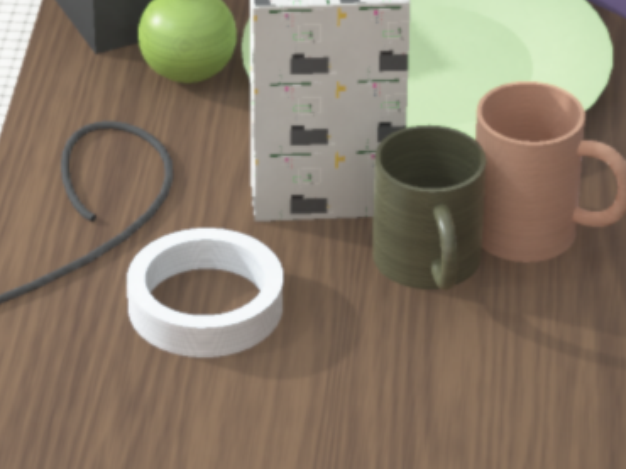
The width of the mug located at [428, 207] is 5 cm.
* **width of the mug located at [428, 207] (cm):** 5
